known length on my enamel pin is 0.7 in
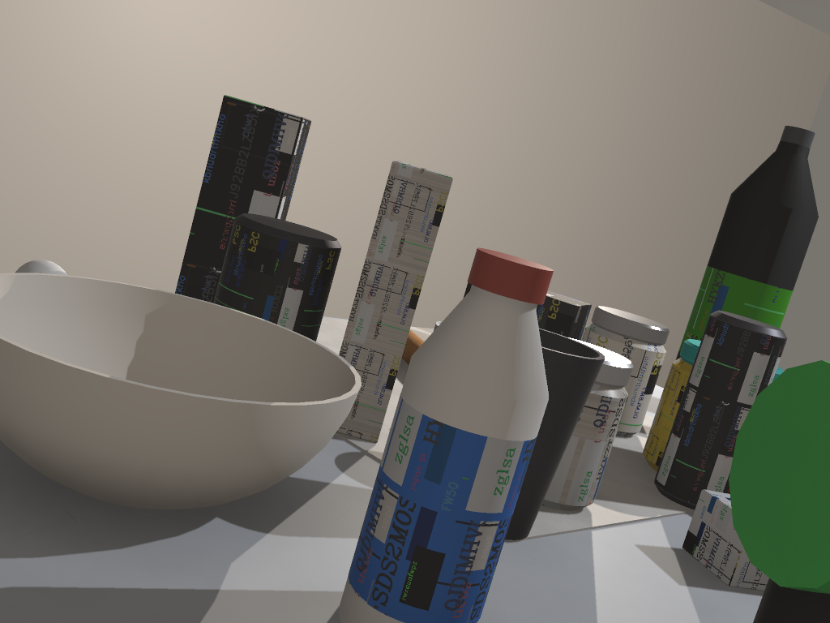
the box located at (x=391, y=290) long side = 6.8 in.
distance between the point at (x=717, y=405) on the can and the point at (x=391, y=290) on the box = 9.4 in.
